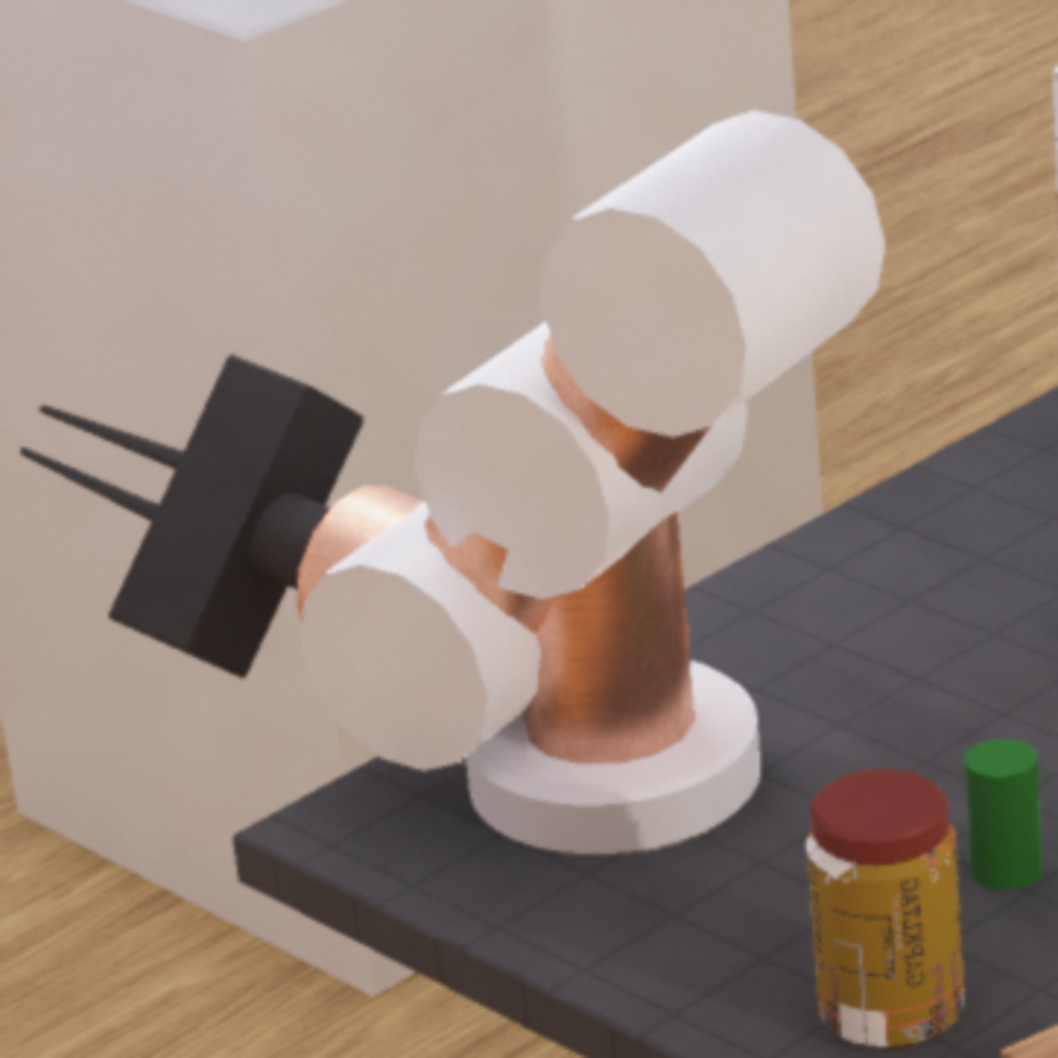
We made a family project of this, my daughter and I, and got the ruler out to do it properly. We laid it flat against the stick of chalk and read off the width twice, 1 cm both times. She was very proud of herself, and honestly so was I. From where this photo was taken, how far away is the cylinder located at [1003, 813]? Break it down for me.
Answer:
Real size ≈ 6.8 cm
Opposite edges: (1000, 740), (1006, 886)
Apparent size = √((1006 − 1000)² + (886 − 740)²) = 146 px
Focal length ≈ 4370 px
Distance from the camera = focal length × real size / apparent size = 4370 × 6.8 / 146 = 203.5 cm
